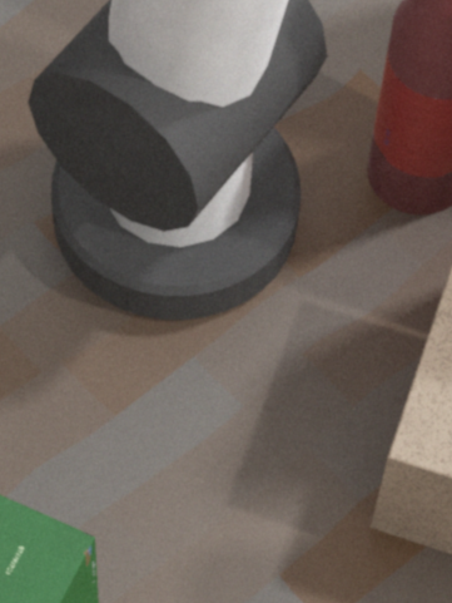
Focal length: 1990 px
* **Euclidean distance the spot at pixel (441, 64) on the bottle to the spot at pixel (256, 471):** 240 mm.
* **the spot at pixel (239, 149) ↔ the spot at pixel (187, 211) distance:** 41 mm.
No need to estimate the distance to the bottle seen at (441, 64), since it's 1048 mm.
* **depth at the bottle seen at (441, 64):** 1048 mm.
